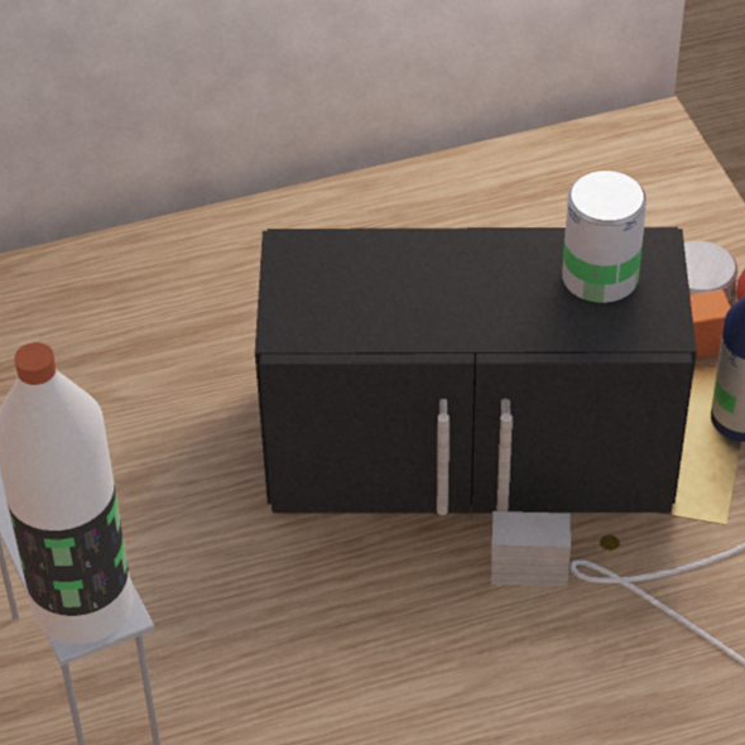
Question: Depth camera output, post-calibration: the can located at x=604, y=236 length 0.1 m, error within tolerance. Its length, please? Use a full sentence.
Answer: The span of the can located at x=604, y=236 along its longest direction is 0.1 m.

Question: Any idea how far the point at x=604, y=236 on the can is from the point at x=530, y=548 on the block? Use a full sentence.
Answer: The 3D distance between the point at x=604, y=236 on the can and the point at x=530, y=548 on the block comes to 0.25 m.

